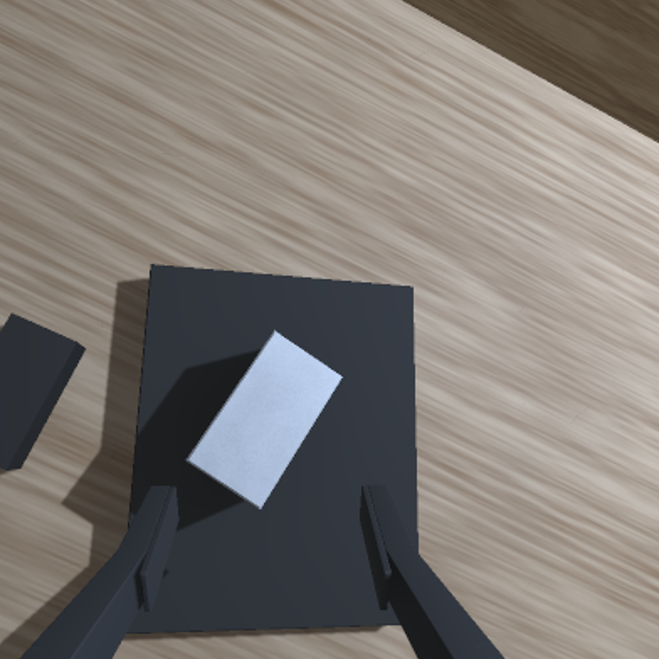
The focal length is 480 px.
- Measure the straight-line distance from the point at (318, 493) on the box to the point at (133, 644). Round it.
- I get 11 centimeters.
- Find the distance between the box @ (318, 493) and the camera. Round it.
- Roughly 23 centimeters from the viewpoint.
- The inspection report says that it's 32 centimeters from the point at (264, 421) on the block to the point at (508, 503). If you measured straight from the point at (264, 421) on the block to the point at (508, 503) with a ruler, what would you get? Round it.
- 32 centimeters
